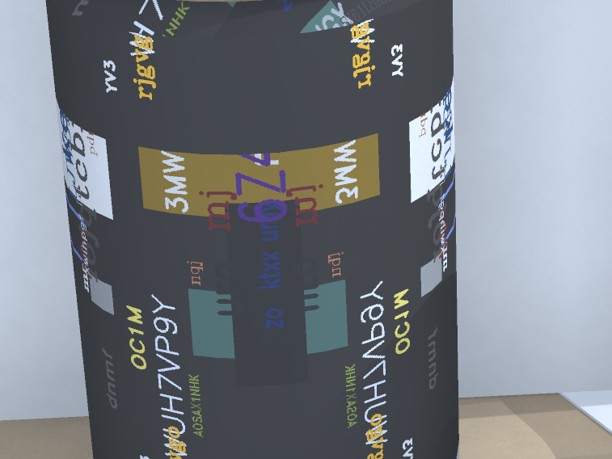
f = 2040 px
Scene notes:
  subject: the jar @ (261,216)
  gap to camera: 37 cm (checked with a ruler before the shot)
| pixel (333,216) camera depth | 37.3 cm. |
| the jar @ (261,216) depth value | 37 cm. |
